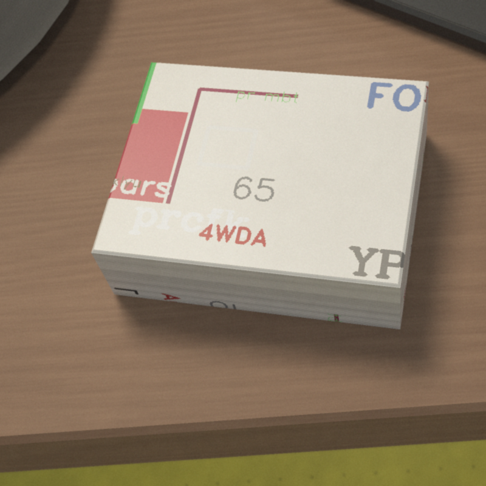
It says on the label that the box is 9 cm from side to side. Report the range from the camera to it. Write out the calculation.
Actual size ≈ 9.0 cm (as stated)
Edges: (118, 169), (416, 205)
Apparent size = √((416 - 118)² + (205 - 169)²) = 300 px
Focal length ≈ 970 px
Distance from the camera = focal length · actual size / apparent size = 970 · 9.0 / 300 = 29.1 cm
